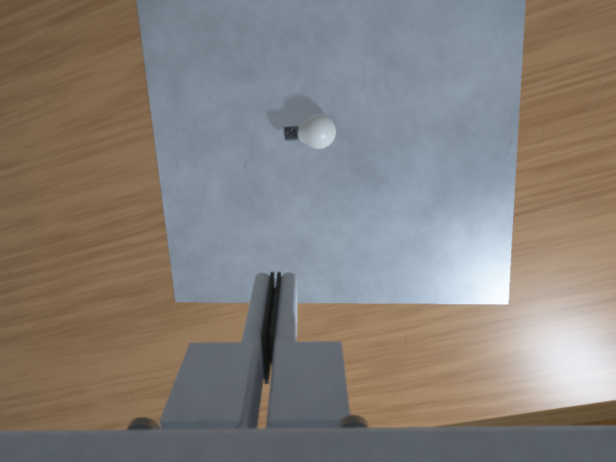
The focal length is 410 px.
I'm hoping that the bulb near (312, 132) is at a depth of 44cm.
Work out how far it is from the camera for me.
35.9cm

